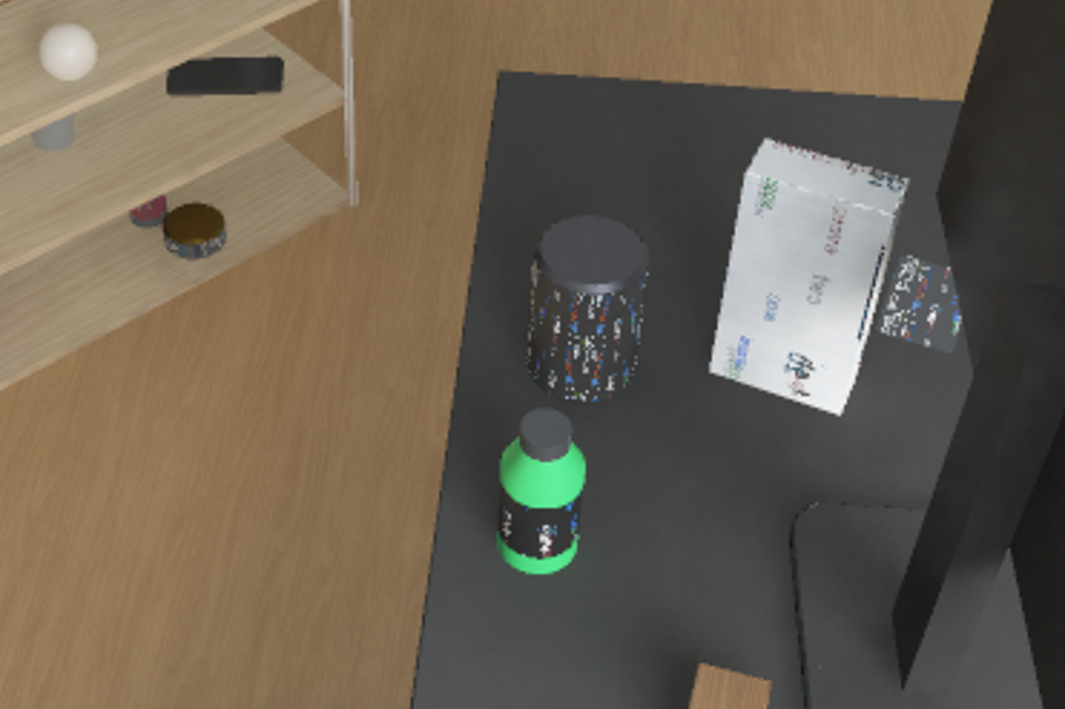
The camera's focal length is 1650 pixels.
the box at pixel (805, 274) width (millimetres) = 92
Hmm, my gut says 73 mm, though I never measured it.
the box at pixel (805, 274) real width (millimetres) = 92
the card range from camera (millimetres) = 1177
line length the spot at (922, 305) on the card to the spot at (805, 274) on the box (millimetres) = 182
